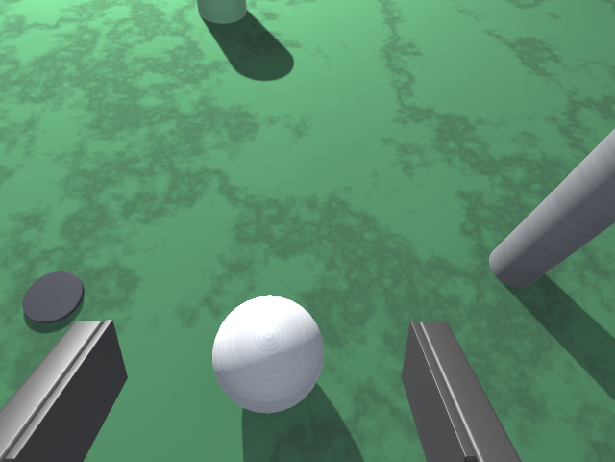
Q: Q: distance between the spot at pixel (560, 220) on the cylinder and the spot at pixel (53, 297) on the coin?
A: I get 0.206 meters.
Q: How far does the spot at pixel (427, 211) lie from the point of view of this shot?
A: Its depth is about 0.202 meters.
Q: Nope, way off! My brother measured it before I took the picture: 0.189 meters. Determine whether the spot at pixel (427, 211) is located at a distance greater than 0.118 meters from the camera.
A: yes
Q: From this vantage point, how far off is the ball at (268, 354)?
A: The depth is 0.11 meters.
